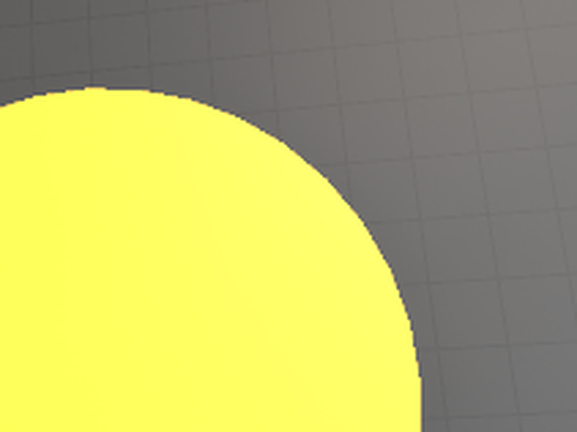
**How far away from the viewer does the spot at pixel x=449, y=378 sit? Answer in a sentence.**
Its depth is about 17.7 centimeters.

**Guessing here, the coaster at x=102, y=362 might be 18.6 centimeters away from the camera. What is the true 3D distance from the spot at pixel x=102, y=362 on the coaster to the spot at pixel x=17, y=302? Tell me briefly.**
1.8 centimeters or so.

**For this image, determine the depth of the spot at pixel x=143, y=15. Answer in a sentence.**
I'd estimate 19.4 centimeters.

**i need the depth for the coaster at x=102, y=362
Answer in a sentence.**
It's 17.2 centimeters away.

